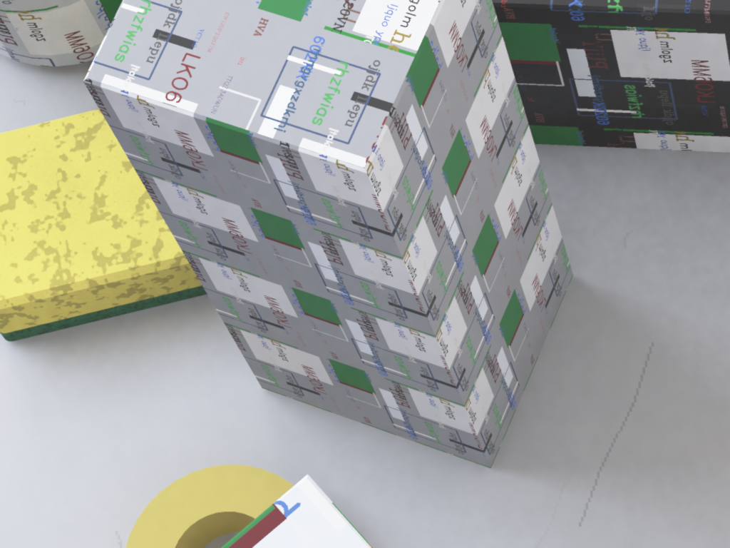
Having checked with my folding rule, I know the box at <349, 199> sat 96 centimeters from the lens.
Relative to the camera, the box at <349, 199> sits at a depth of 96 centimeters.
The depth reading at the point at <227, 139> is 95.6 centimeters.
